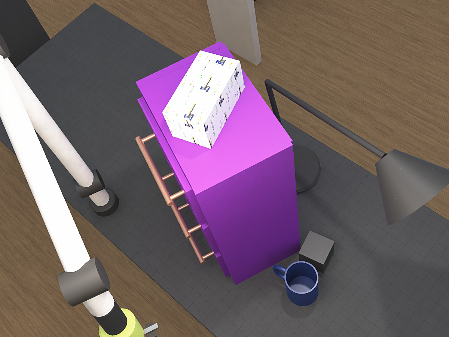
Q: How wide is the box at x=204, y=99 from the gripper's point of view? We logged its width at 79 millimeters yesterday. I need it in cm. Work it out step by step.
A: Real size: about 7.9 cm (your figure)
So the width is 7.9 cm.
